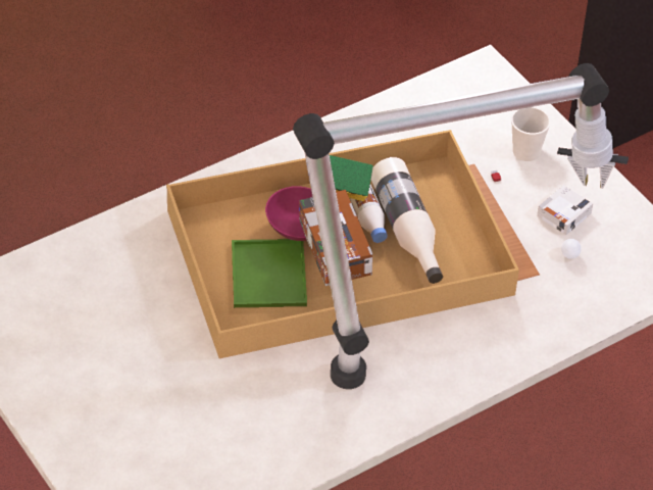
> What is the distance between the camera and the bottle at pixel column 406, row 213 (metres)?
Approximately 4.27 m
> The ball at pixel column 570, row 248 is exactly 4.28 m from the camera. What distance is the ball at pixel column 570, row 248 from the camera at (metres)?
4.28 m
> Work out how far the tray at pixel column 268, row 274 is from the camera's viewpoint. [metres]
Approximately 4.25 m
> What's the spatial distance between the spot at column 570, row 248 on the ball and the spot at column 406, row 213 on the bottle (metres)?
Approximately 0.33 m
